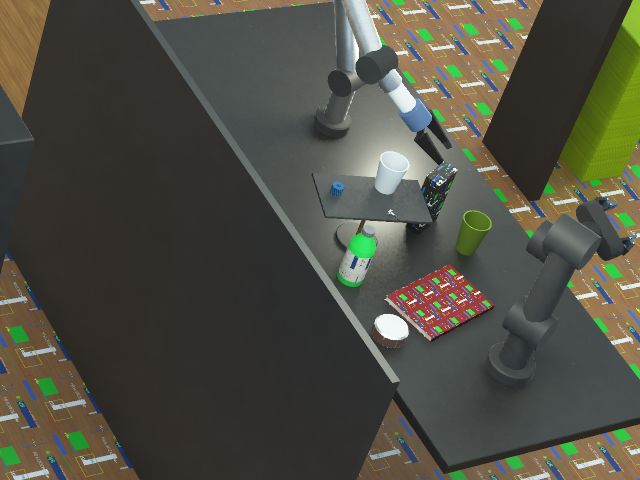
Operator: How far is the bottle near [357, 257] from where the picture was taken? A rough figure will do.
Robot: 511cm.
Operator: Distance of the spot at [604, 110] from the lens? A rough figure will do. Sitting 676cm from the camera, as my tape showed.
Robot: 676cm.
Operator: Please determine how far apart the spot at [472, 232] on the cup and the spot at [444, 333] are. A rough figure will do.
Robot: 31cm.
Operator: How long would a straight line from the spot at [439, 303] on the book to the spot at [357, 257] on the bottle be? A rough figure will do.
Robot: 24cm.
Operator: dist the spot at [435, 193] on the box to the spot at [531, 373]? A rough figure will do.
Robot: 52cm.
